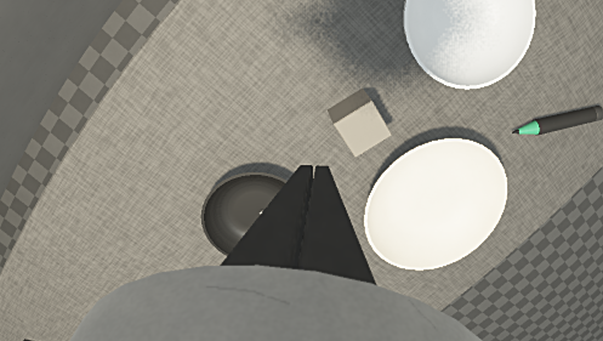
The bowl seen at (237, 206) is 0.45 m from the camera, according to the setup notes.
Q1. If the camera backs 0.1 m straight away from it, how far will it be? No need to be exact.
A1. 0.55 m.

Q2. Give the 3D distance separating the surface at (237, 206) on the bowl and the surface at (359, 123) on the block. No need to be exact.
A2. 0.16 m.

